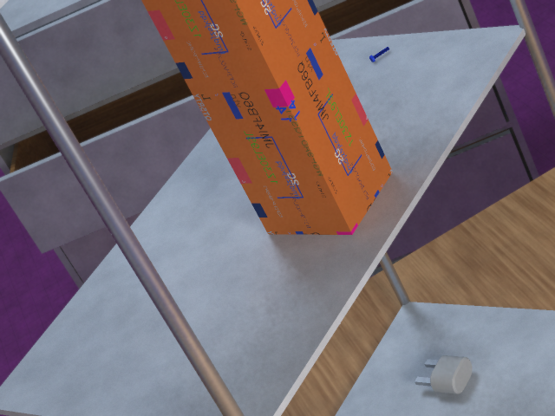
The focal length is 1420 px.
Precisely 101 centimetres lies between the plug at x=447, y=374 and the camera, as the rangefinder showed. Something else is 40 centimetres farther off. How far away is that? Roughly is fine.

141 centimetres

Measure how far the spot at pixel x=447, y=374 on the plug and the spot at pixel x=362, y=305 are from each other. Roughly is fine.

16 centimetres

